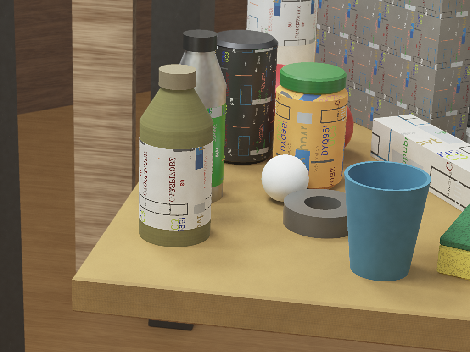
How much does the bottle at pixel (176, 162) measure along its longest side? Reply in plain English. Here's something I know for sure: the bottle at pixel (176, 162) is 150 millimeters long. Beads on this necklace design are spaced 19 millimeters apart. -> The answer is 150 millimeters.
